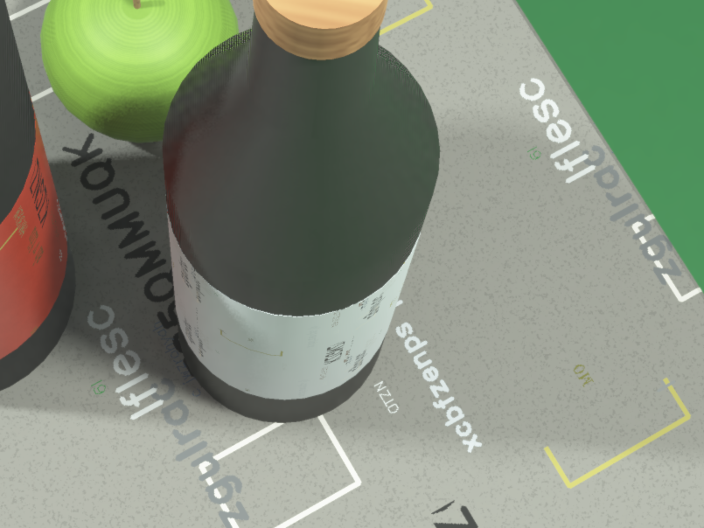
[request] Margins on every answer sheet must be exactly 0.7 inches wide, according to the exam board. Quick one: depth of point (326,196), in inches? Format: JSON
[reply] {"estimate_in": 18.8}
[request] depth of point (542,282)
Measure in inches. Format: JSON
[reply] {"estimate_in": 27.6}
